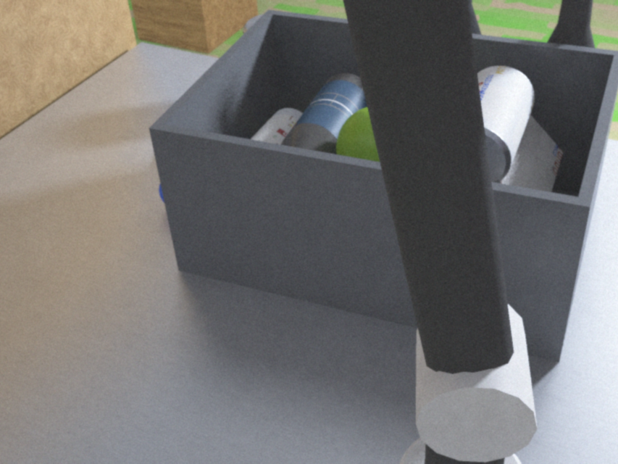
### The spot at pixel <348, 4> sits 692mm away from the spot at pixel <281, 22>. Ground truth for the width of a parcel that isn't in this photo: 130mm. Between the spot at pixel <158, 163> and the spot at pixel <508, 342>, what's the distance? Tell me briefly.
Straight line: 482mm.

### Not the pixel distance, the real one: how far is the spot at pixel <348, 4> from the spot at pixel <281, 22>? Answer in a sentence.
I get 692mm.

